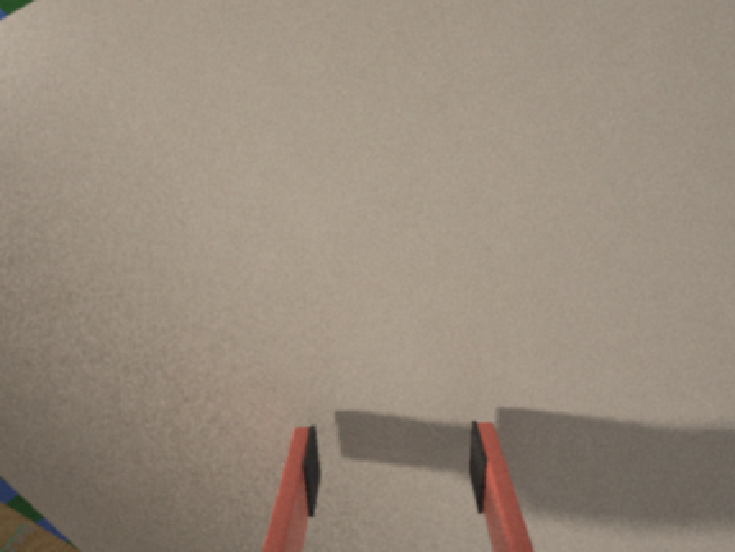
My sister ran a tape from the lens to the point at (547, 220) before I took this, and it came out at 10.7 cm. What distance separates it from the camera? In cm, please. 10.7 cm.
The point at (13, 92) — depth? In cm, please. 10.2 cm.
